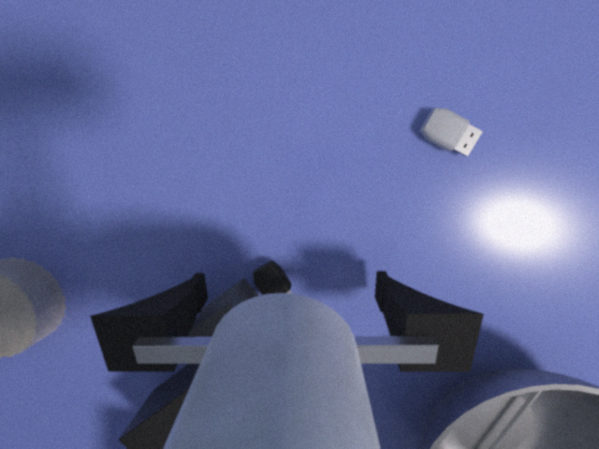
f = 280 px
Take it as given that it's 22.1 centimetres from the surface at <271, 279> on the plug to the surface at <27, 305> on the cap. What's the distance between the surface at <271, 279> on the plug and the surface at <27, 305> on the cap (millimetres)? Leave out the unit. 221
